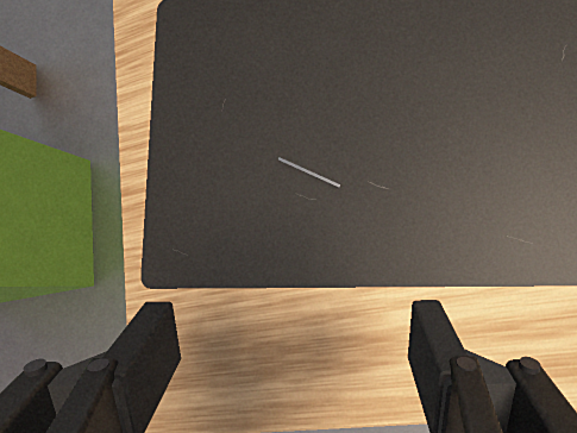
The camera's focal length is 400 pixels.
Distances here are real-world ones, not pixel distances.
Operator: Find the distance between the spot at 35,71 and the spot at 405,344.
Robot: 2.138 m
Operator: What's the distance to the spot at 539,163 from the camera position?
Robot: 0.248 m
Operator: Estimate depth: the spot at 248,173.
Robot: 0.328 m
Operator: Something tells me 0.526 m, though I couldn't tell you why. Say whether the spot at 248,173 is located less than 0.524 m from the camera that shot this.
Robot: Yes
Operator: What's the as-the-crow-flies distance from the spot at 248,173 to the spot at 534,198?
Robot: 0.21 m
